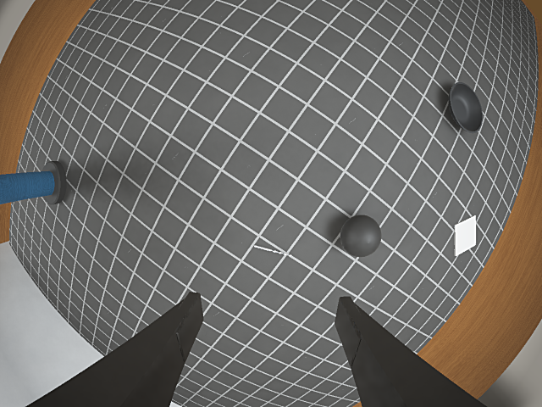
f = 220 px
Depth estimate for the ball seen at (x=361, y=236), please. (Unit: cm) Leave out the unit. 25.5
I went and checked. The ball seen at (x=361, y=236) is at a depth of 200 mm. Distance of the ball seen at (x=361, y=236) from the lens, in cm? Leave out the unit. 20
